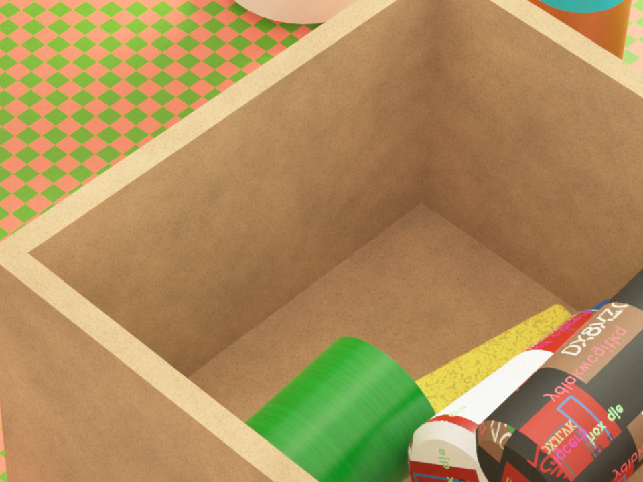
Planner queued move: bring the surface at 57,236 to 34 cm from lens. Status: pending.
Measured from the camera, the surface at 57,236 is 115 cm away.
